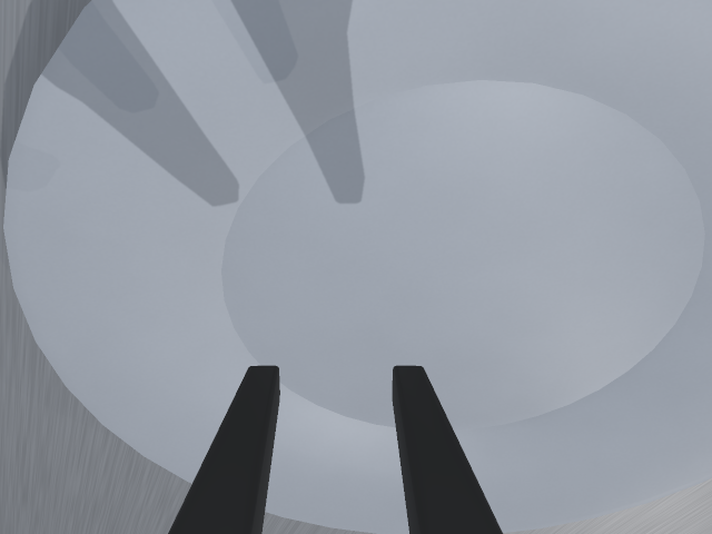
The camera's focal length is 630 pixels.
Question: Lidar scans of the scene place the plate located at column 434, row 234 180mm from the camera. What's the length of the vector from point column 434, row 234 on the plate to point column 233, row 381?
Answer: ~91mm

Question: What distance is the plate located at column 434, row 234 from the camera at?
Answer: 180mm

